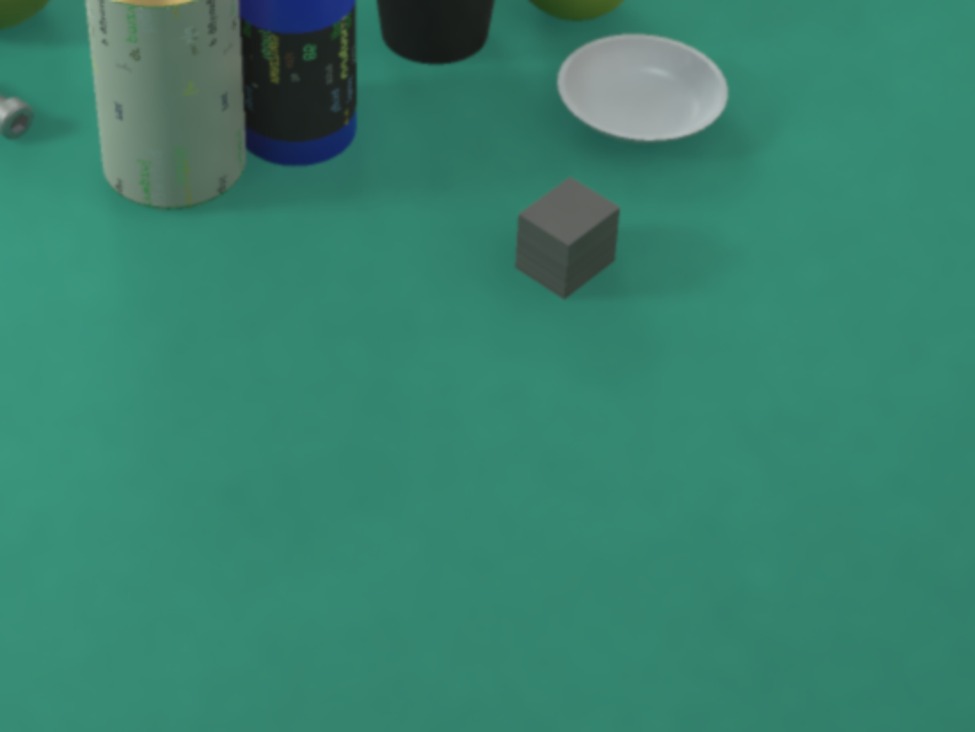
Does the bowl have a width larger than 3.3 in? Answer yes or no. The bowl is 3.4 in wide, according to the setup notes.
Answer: yes
